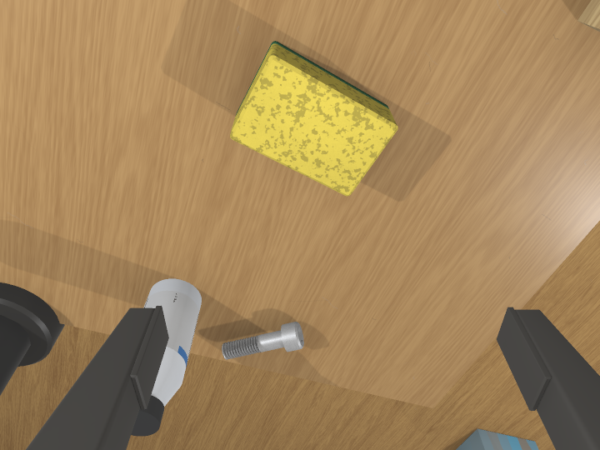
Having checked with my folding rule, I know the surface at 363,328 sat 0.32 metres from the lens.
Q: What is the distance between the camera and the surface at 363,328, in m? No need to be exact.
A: 0.32 metres
